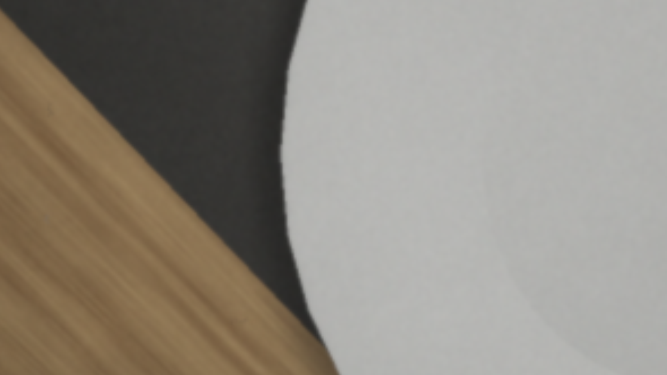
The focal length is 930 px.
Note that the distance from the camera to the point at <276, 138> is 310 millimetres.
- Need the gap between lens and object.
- 310 millimetres
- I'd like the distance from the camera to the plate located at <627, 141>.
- 301 millimetres
